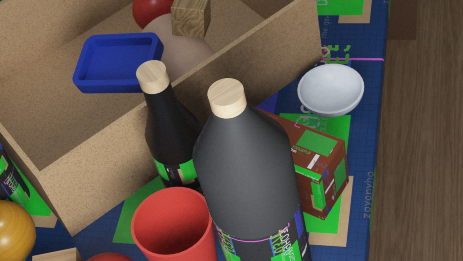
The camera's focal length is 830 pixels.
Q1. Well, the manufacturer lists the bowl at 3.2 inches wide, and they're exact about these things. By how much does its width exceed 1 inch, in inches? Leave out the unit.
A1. 2.2

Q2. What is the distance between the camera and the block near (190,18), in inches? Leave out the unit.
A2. 40.3

